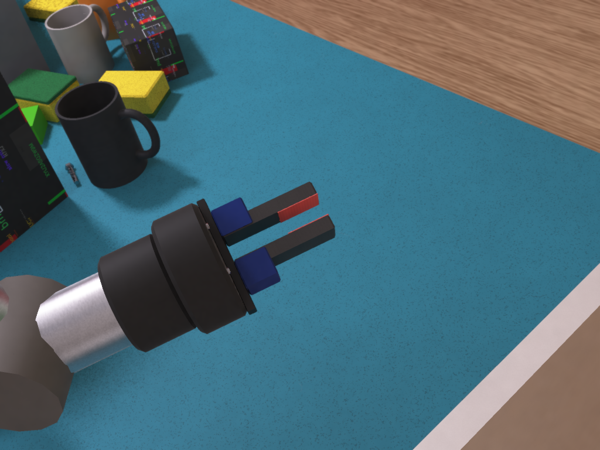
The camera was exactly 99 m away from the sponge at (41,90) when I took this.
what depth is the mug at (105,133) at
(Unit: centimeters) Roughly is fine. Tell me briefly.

I'd estimate 82 cm.

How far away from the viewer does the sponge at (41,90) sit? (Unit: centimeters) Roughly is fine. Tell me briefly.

That 99 m doesn't fit this picture. I'd estimate 99 cm.

